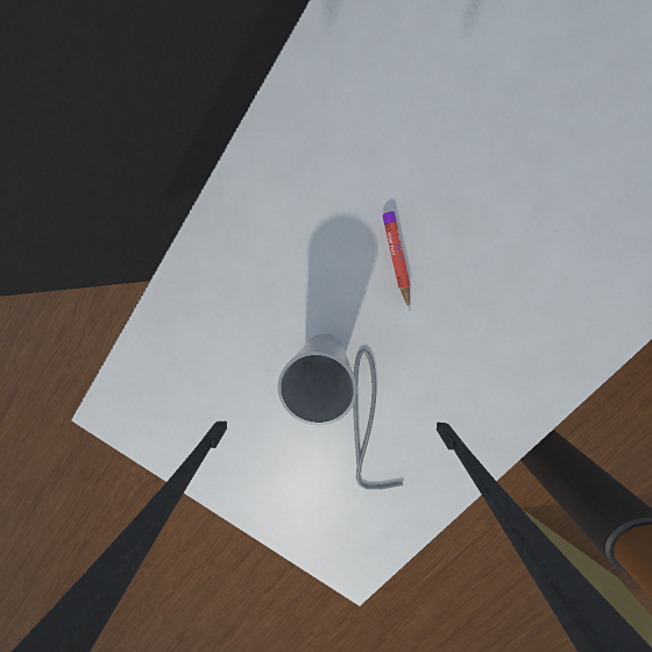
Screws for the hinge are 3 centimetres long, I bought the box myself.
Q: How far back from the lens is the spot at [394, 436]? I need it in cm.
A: approximately 37.9 cm
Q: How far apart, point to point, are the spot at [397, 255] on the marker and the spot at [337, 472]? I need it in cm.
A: approximately 29.9 cm
